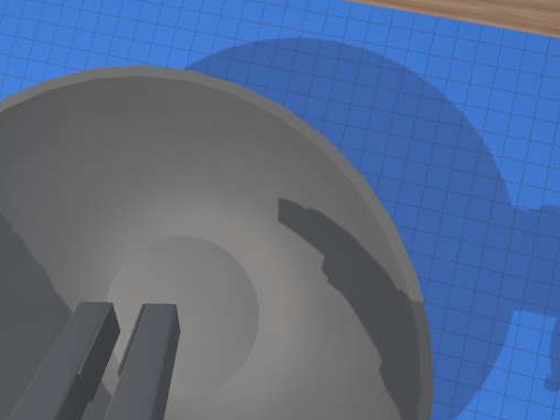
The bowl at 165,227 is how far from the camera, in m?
0.16 m

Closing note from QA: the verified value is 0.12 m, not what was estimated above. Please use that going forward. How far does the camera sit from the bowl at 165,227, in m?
0.12 m

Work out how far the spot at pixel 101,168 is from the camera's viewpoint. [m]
0.11 m

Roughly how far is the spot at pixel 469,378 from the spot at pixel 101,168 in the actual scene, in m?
0.12 m

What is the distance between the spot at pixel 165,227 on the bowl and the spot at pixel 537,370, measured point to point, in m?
0.12 m

